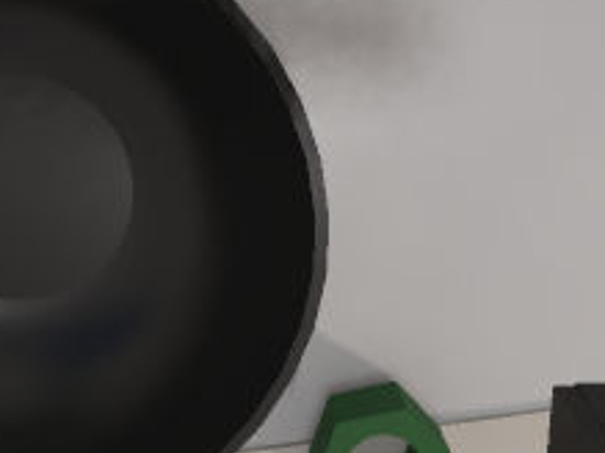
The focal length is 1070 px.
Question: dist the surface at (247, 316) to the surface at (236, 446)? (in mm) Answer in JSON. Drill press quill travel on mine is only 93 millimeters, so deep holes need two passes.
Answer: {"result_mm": 32}

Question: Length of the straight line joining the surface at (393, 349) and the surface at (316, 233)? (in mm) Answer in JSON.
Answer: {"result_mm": 74}

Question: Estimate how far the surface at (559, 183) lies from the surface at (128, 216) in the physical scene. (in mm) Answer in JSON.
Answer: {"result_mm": 113}

